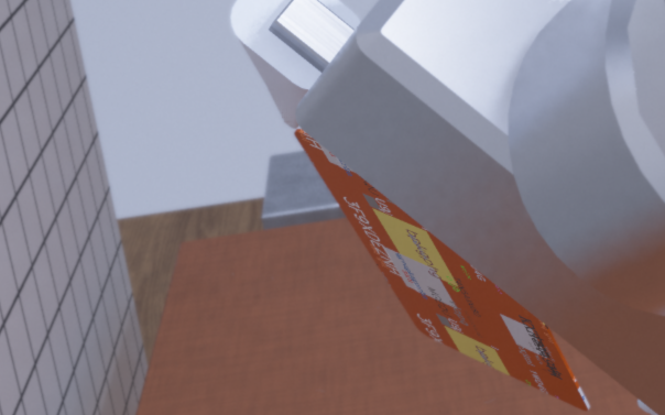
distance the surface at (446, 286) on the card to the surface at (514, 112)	13.6 cm
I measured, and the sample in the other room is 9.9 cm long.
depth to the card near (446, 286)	38.3 cm
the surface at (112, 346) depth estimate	120.6 cm
